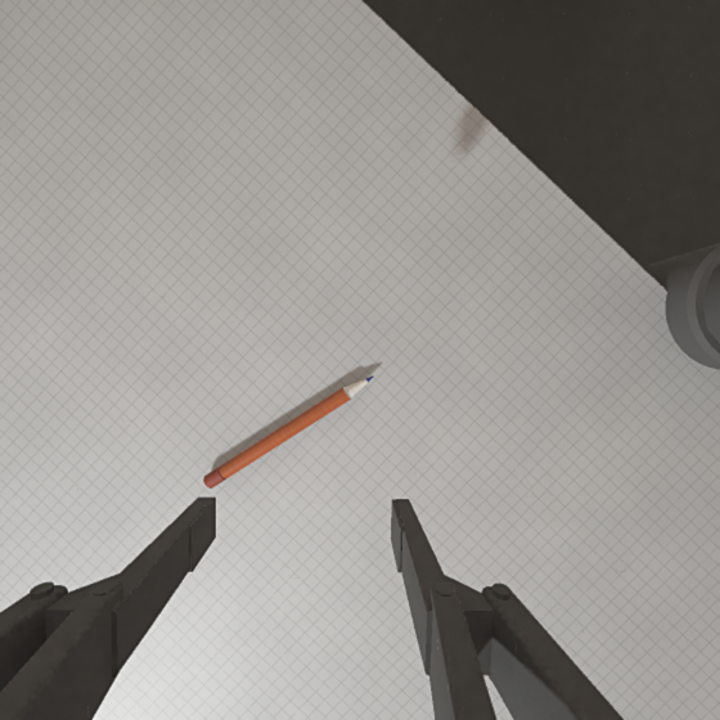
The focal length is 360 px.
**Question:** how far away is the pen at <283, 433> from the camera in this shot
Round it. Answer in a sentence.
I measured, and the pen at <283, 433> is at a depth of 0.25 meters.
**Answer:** That's 0.25 meters.

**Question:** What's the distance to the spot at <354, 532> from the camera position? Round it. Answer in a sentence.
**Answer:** That's 0.26 meters.

